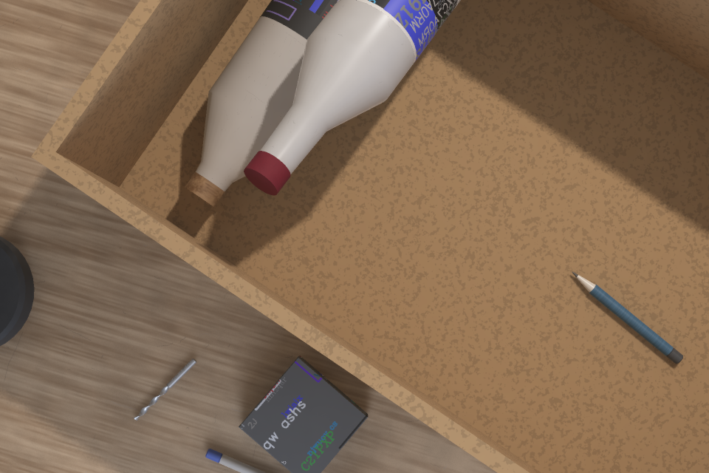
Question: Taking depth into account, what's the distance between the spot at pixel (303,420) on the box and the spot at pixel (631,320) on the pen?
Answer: Roughly 29.9 cm.

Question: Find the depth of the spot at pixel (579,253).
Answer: Roughly 100.7 cm.

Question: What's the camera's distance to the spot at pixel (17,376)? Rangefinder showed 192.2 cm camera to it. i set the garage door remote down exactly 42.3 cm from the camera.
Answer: 192.2 cm.

